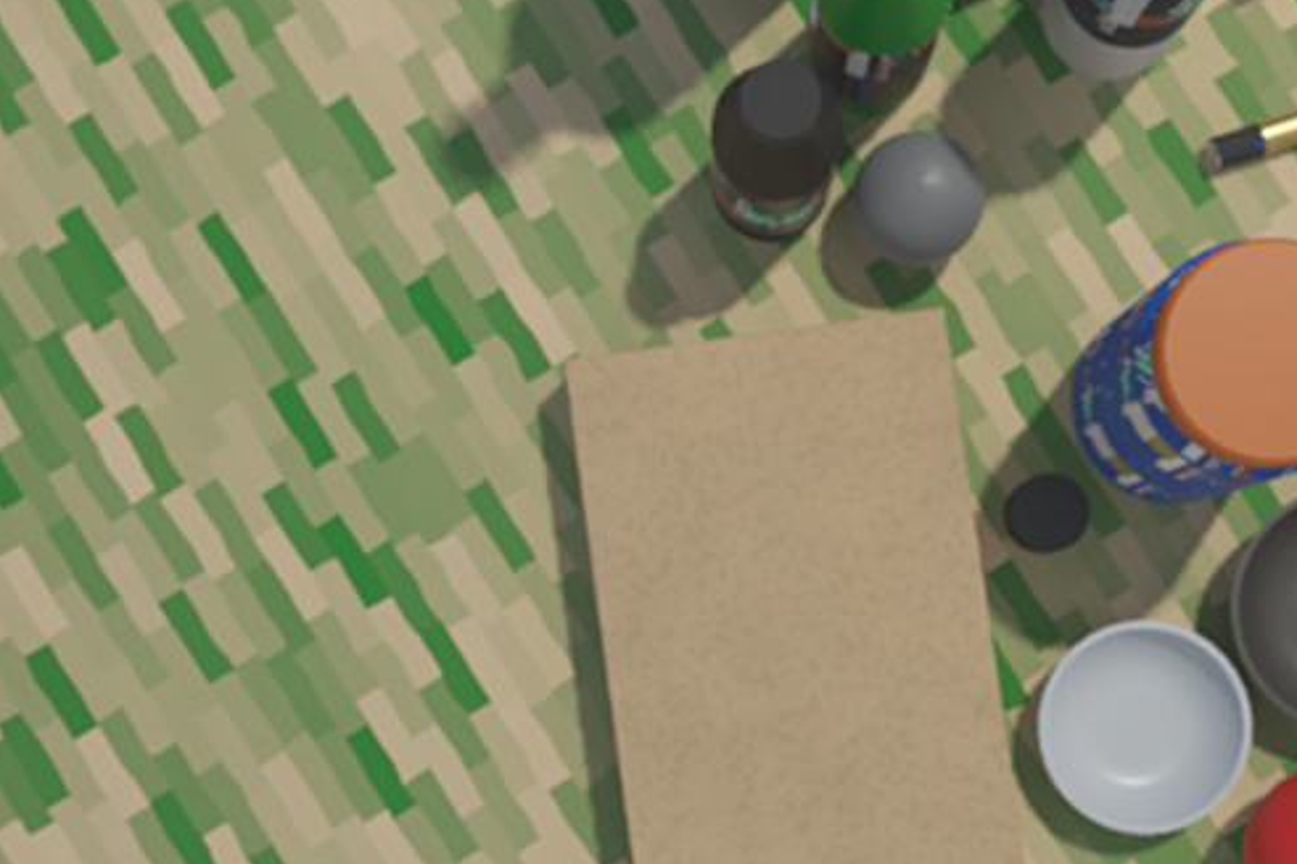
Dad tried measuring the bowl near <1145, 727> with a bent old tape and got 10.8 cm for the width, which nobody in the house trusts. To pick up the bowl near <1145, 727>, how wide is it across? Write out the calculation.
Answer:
Depth ~ 73.8 cm
Edges: (1069, 652), (1219, 802)
Span in the image = sqrt((1219 - 1069)**2 + (802 - 652)**2) = 212 px
Focal length ~ 1740 px
Physical span = depth * span in the image / focal length = 73.8 * 212 / 1740 = 9.0 cm
